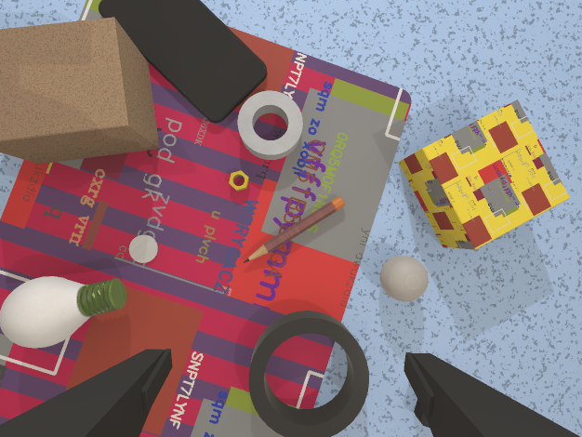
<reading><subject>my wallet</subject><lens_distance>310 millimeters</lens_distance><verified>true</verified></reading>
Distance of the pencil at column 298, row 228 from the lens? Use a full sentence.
The distance from the camera to the pencil at column 298, row 228 is 279 millimeters.

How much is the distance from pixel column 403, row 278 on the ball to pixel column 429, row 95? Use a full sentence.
Between pixel column 403, row 278 on the ball and pixel column 429, row 95, the distance is 181 millimeters.

